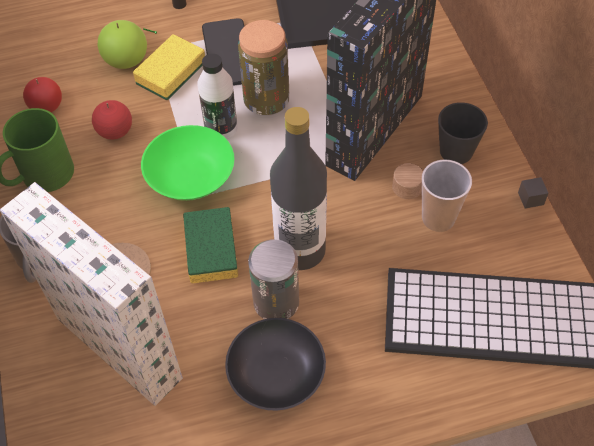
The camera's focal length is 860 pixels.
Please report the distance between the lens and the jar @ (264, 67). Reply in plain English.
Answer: Roughly 134.4 cm from the viewpoint.
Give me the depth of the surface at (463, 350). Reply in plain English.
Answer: I'd estimate 118.5 cm.
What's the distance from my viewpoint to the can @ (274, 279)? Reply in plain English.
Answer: I'd estimate 113 cm.
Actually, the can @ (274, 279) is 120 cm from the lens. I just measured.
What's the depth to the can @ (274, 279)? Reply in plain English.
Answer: Using the given value, 120 cm.
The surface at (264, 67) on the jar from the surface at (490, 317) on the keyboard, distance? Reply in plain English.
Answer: 54.3 cm
